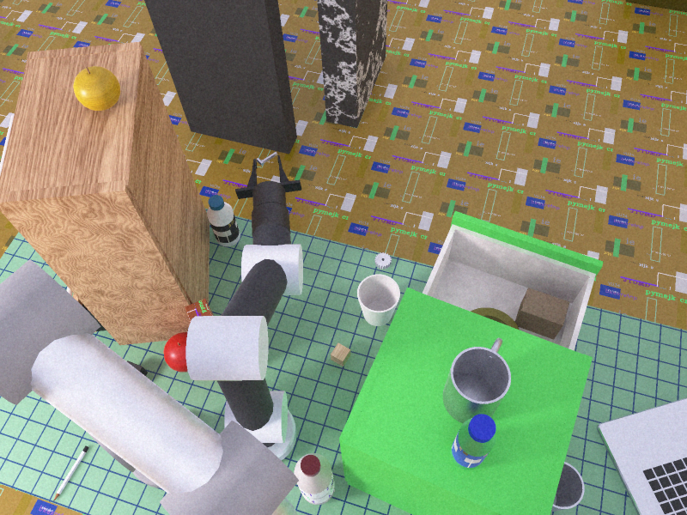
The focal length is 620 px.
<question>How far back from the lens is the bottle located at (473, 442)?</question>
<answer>Approximately 726 mm.</answer>
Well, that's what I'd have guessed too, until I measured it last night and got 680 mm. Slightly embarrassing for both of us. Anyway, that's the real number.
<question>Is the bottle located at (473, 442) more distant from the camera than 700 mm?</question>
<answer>No.</answer>
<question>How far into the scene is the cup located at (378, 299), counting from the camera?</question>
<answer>Approximately 1179 mm.</answer>
